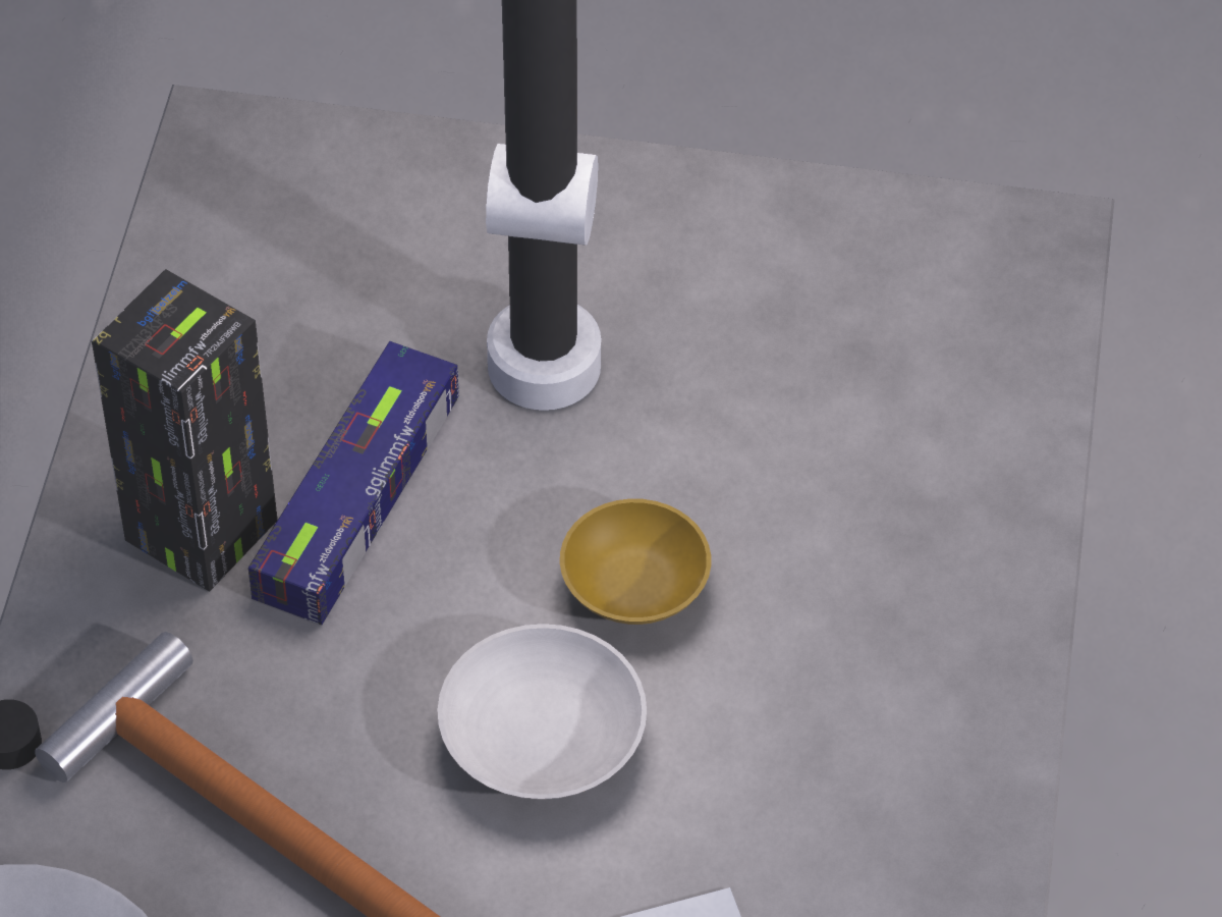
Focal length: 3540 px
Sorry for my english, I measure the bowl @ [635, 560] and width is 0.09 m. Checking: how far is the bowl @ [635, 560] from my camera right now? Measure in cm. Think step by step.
Physical span = 9.0 cm (as stated)
Edges: (560, 561), (710, 561)
Apparent span = 710 − 560 = 150 px
Distance from the camera = focal length × physical span / apparent span = 3540 × 9.0 / 150 = 212.4 cm
